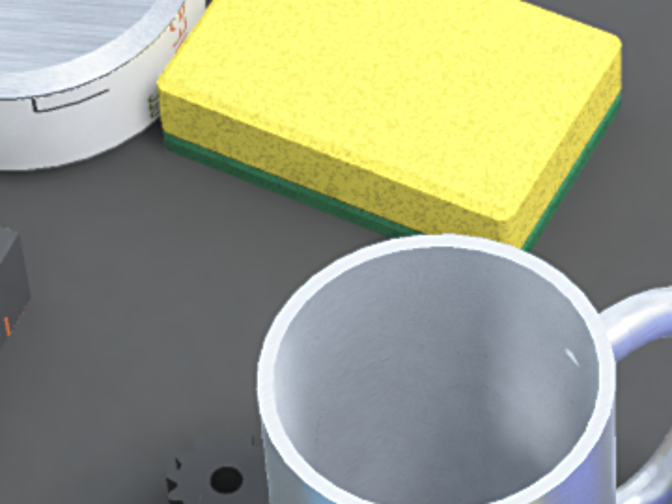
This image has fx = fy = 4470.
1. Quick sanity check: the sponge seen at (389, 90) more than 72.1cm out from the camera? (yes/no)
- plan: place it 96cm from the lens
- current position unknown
Yes.
